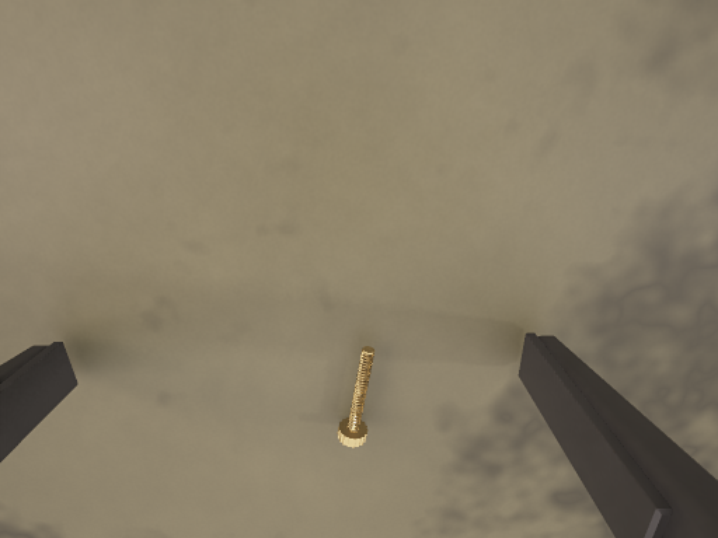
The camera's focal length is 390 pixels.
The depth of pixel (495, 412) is 9.9 cm.
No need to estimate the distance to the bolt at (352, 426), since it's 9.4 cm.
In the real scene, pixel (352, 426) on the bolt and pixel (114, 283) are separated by 6.2 cm, point to point.
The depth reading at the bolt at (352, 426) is 9.4 cm.
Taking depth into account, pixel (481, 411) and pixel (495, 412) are 0.4 cm apart.
